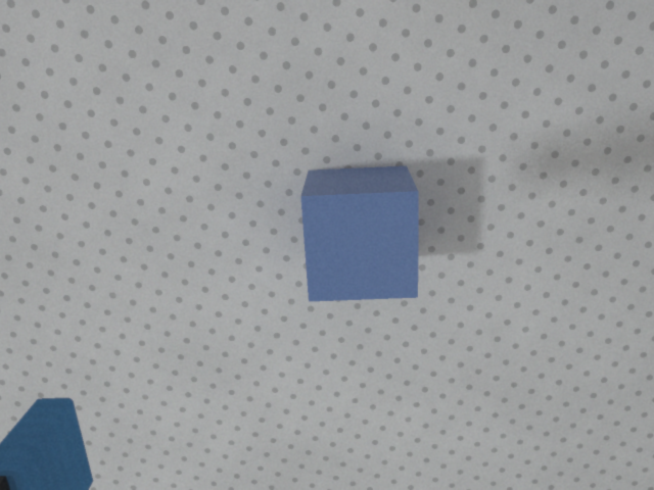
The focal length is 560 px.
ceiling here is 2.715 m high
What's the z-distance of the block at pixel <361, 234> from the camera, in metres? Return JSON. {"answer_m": 0.218}
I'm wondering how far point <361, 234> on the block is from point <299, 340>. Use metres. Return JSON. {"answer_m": 0.09}
